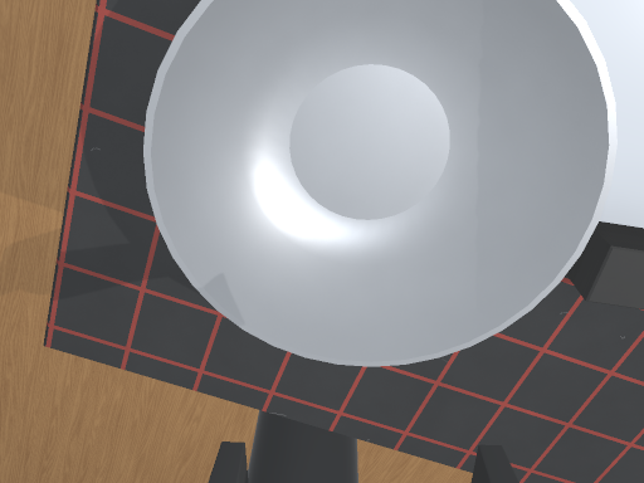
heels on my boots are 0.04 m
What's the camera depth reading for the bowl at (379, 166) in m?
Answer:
0.26 m.
